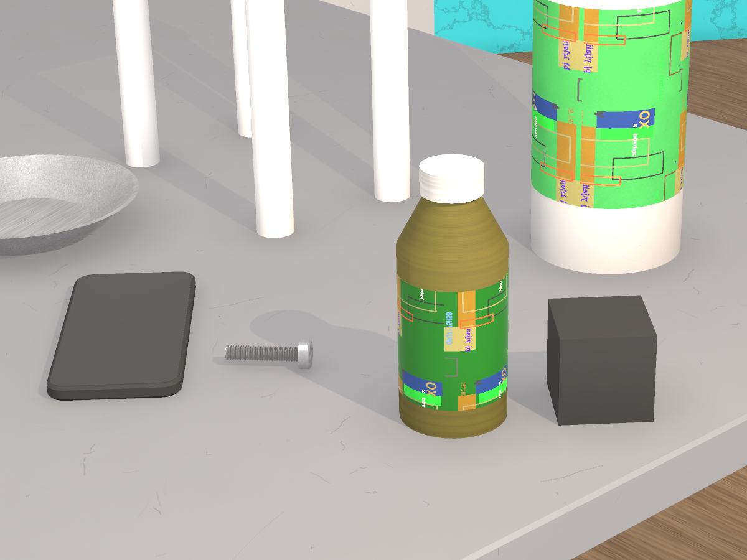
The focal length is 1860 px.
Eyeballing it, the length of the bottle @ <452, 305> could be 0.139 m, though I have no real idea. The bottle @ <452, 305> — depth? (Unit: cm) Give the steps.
True span ≈ 13.6 cm
Edges: (452, 154), (452, 438)
Apparent span = 438 - 154 = 284 px
Distance = focal length · true span / apparent span = 1860 · 13.6 / 284 = 89.1 cm
